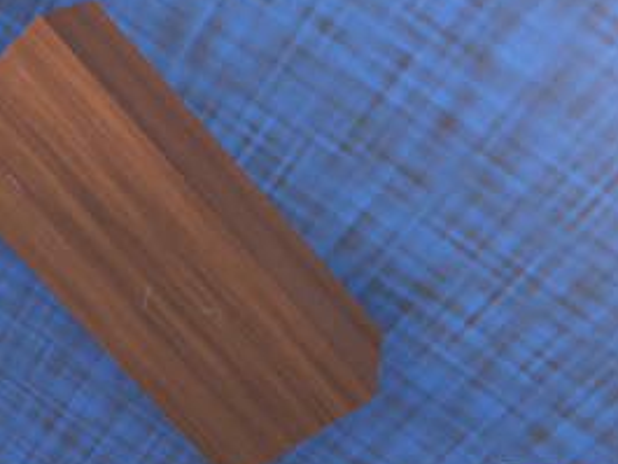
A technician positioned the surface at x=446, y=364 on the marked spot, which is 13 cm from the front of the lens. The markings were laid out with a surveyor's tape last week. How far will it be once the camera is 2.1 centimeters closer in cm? 10.9
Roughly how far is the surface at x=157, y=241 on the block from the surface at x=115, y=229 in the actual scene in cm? 0.6
